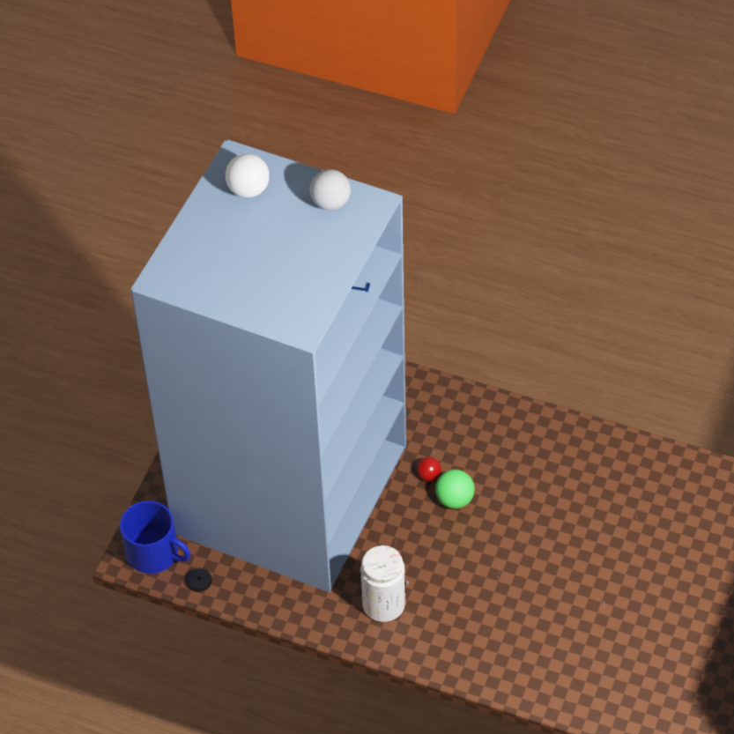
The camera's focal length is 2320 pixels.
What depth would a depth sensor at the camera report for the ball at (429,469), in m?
The camera is separated from the ball at (429,469) by 4.04 m.

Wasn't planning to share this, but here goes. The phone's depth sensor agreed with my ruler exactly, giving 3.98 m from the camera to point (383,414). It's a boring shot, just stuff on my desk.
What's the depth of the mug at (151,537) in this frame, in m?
Seen from the camera, the mug at (151,537) lies at a depth of 4 m.

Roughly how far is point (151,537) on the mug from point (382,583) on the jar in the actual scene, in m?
In the real scene, point (151,537) on the mug and point (382,583) on the jar are separated by 0.45 m, point to point.

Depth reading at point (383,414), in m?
The camera is separated from point (383,414) by 3.98 m.

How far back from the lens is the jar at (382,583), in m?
The distance between the lens and the jar at (382,583) is 3.8 m.

